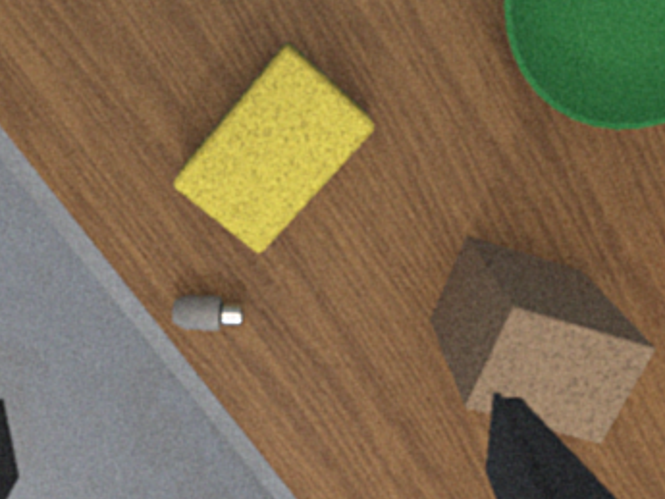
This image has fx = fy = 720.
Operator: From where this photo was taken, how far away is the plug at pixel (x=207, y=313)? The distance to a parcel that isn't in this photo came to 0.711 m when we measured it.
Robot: The plug at pixel (x=207, y=313) sits about 0.411 m away.
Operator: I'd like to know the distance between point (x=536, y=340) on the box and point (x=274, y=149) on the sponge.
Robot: 0.157 m
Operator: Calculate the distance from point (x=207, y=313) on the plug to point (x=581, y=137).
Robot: The distance is about 0.23 m.
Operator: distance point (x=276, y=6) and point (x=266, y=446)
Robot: Looks like 0.271 m.
